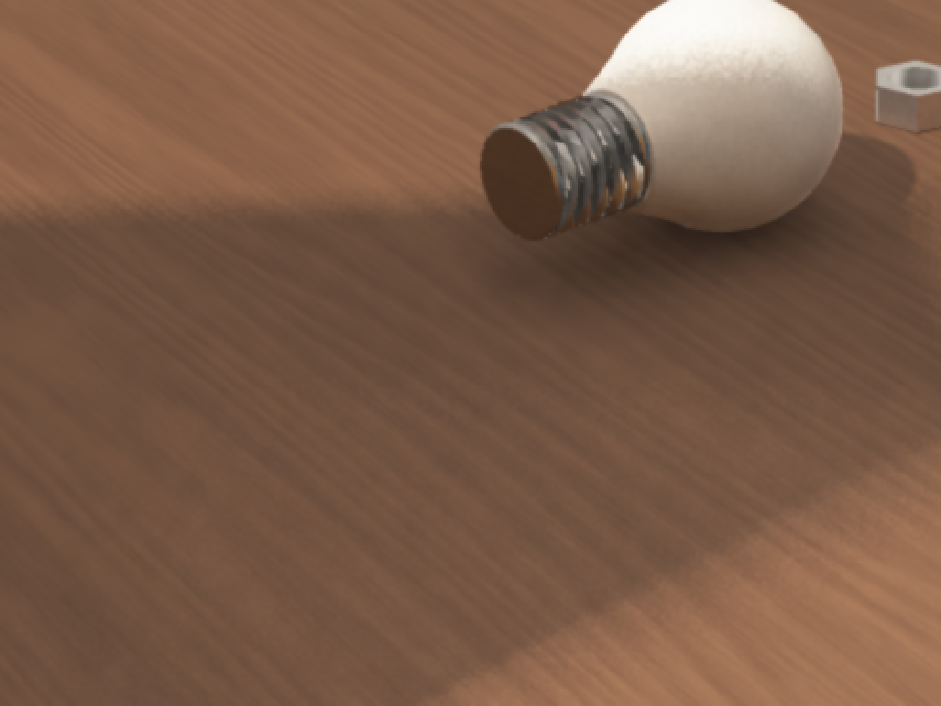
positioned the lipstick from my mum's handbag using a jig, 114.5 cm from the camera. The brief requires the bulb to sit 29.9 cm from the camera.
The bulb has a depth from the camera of 44.4 cm.
